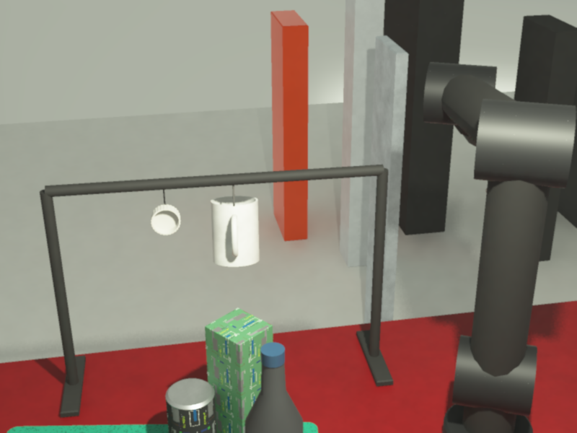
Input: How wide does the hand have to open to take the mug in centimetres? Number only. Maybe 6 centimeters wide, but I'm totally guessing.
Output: 8
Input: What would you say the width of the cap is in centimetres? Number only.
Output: 5
